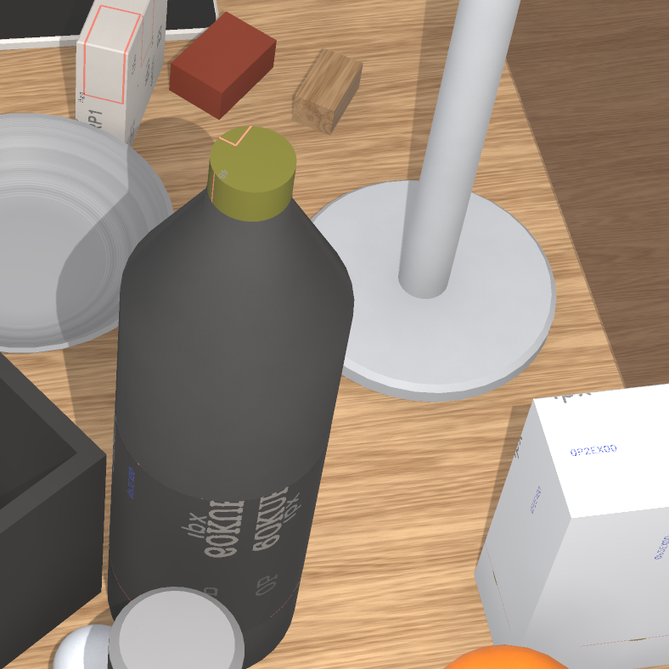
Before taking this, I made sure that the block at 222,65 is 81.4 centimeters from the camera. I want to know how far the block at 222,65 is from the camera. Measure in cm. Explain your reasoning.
Distance from the camera ≈ 81.4 cm (given)
No estimate is needed, so the answer is 81.4 cm.
